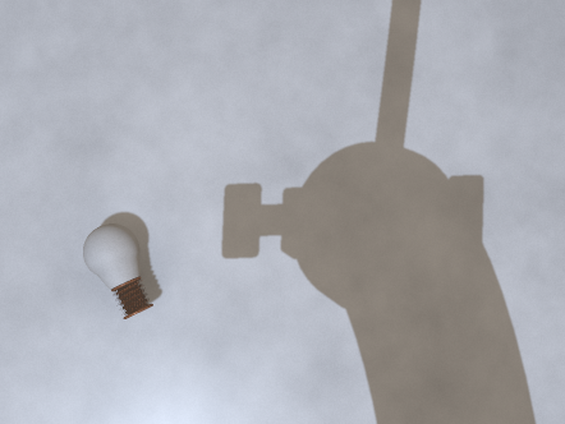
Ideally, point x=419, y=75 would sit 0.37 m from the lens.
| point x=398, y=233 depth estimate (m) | 0.35 |
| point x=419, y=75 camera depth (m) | 0.36 |
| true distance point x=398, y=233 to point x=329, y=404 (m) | 0.1 |
